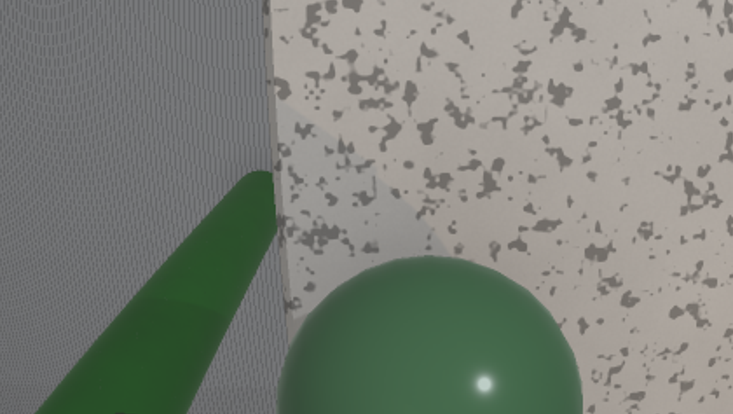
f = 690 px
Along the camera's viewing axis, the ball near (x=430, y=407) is 9.8cm out.
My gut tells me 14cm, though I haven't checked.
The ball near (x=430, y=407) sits 9.8cm from the camera.
